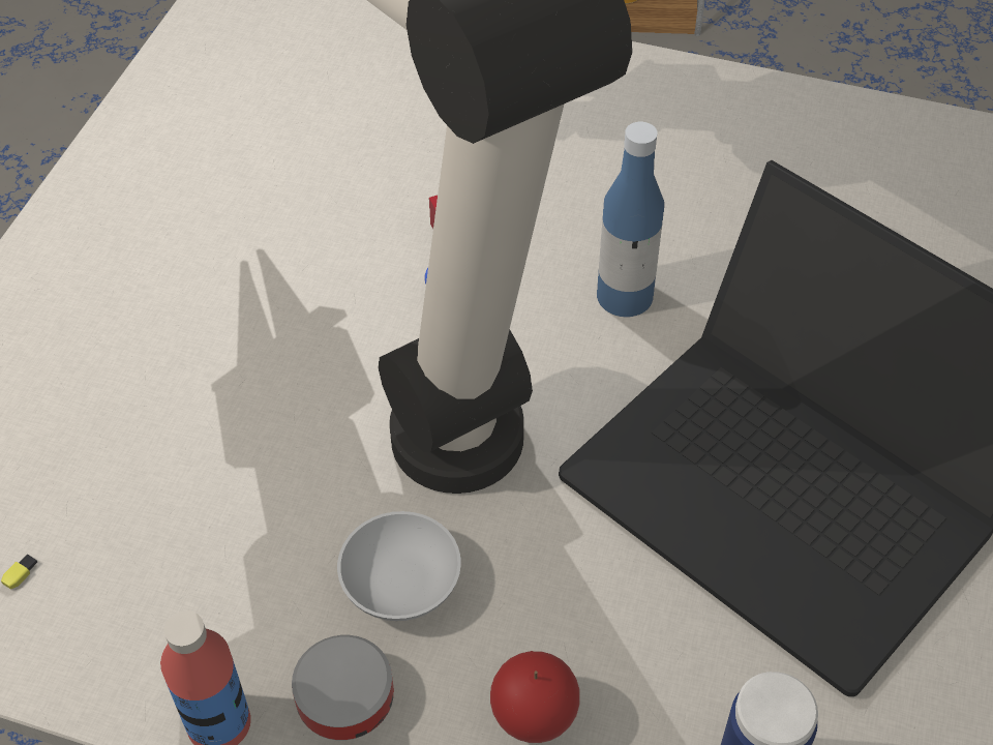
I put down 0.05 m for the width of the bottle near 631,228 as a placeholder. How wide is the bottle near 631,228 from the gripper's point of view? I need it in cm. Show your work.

Distance from the camera ≈ 140.4 cm
Opposite edges: (603, 215), (662, 222)
Size in pixels = √((662 - 603)² + (222 - 215)²) = 59 px
Focal length ≈ 1430 px
Physical size = distance from the camera · size in pixels / focal length = 140.4 · 59 / 1430 = 5.8 cm
